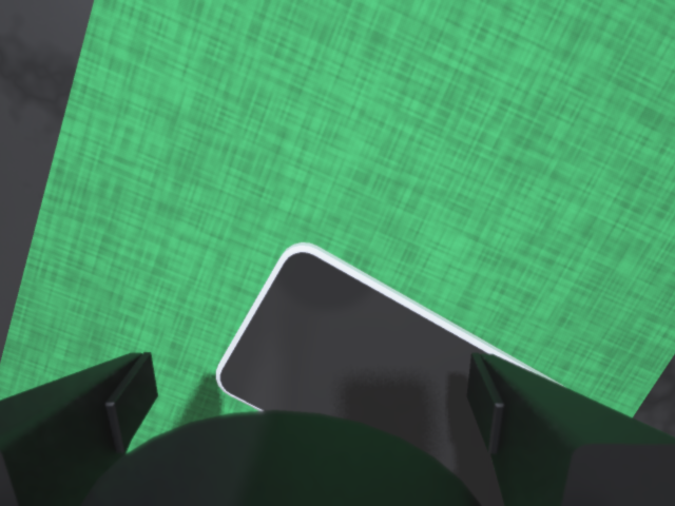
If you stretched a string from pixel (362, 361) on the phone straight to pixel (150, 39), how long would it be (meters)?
The segment joining pixel (362, 361) on the phone and pixel (150, 39) has a length of 0.14 m.
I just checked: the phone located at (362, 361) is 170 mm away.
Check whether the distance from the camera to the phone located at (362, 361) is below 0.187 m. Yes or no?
yes
